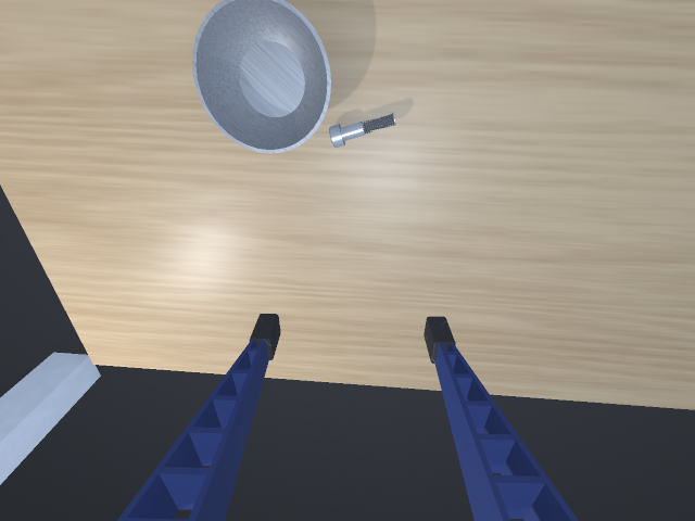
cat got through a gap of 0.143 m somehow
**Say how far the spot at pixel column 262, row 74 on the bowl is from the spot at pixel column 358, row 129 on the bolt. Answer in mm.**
94 mm

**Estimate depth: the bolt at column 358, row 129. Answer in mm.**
275 mm

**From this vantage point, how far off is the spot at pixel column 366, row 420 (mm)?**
1632 mm

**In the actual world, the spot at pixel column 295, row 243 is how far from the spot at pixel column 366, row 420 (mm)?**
1541 mm

